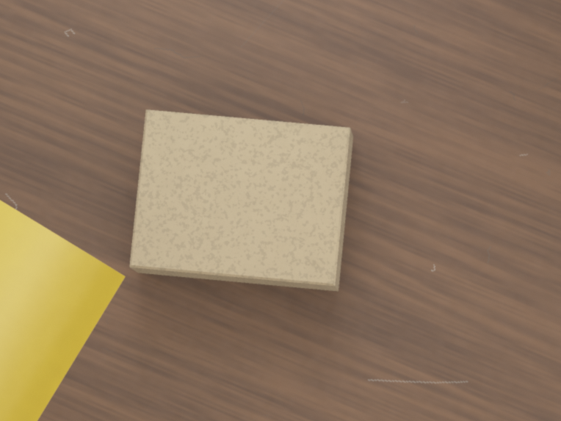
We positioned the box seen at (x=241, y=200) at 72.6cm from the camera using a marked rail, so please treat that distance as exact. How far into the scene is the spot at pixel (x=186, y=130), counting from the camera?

roughly 72.9cm

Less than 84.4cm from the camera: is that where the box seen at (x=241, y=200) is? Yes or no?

yes

